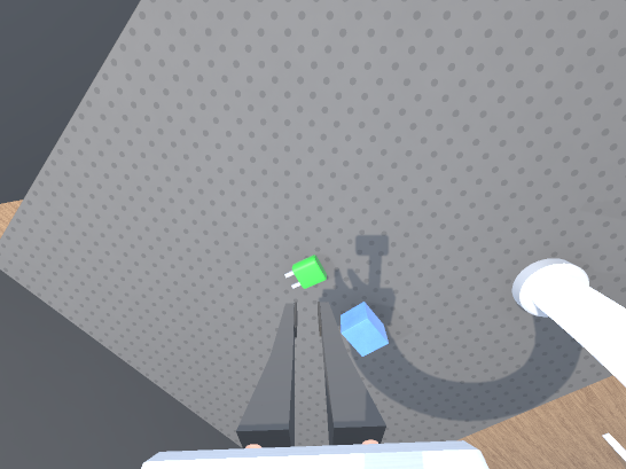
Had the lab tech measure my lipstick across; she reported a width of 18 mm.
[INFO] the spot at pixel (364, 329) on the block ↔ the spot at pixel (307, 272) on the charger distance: 123 mm.
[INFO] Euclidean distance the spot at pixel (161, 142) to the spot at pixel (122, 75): 91 mm.
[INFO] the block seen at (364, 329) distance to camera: 397 mm.
